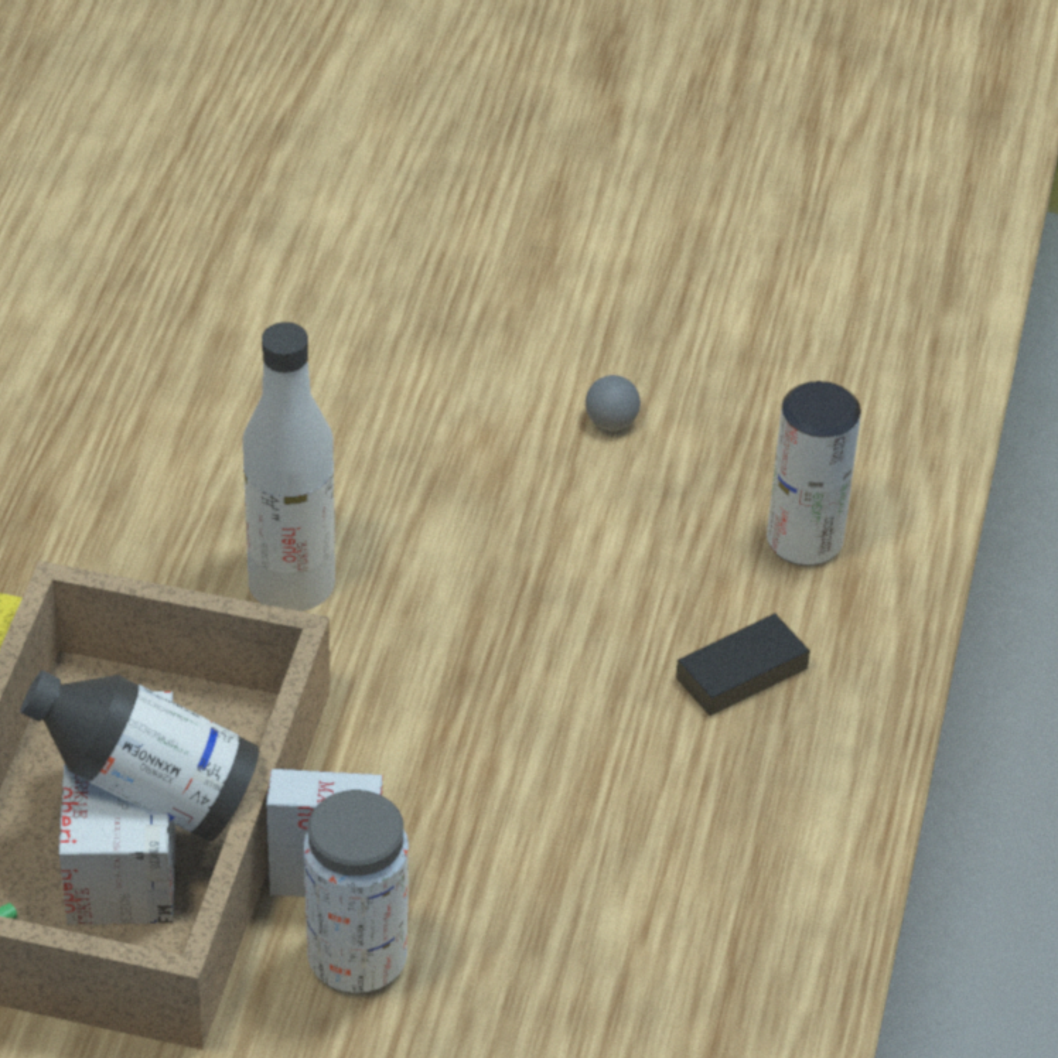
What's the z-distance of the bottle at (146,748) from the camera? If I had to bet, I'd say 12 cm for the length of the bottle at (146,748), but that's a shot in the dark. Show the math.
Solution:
Actual size ≈ 14.8 cm
Opposite edges: (28, 690), (242, 797)
Apparent size = √((242 − 28)² + (797 − 690)²) = 239 px
Focal length ≈ 3580 px
Depth = focal length × actual size ÷ apparent size = 3580 × 14.8 ÷ 239 = 221.7 cm
